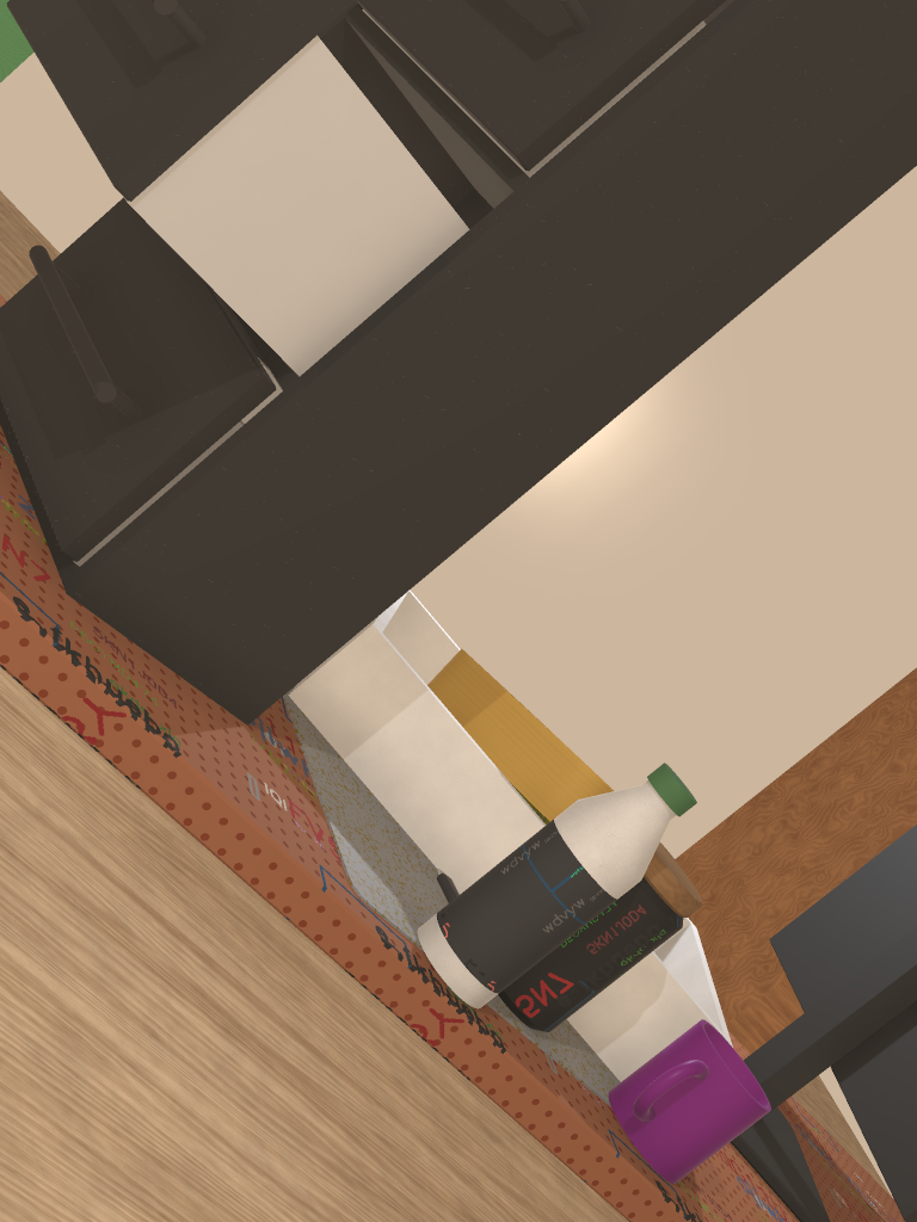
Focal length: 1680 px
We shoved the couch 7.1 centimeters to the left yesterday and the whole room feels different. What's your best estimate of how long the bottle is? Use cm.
17.9 cm

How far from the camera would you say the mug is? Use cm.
106.5 cm

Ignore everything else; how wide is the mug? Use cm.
7 cm

